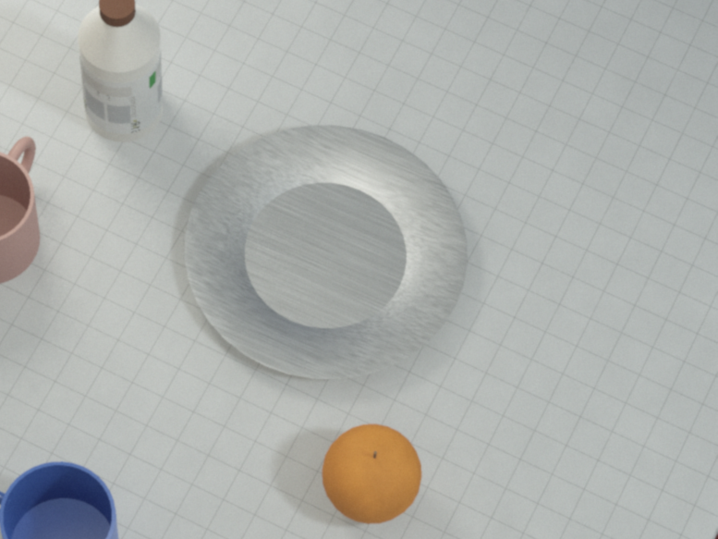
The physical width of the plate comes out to 0.24 meters.
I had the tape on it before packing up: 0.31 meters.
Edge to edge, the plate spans 0.31 meters.
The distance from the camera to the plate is 2.71 meters.
